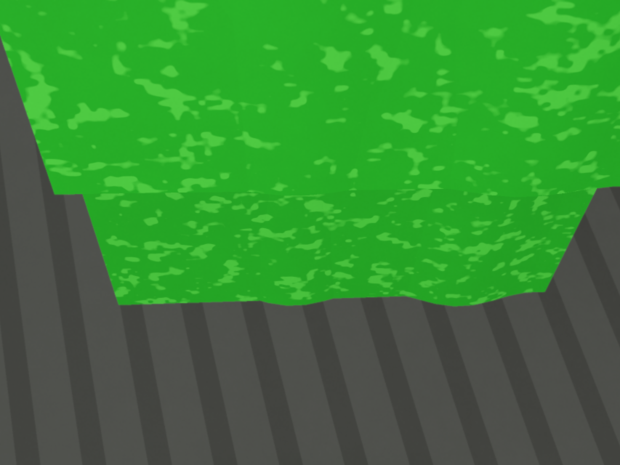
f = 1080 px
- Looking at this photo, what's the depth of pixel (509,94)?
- ~264 mm.
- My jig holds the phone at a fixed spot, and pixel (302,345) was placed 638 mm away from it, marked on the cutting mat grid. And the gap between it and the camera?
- 638 mm.
